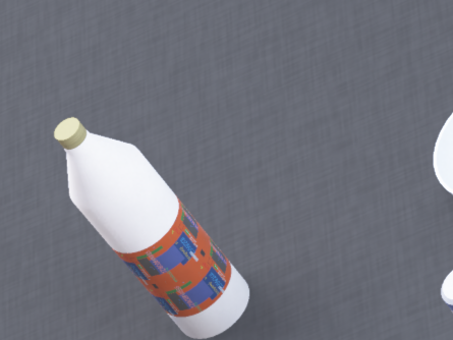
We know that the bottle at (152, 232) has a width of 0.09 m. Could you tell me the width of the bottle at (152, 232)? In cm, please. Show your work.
Physical size = 9.0 cm (as stated)
So the width is 9.0 cm.
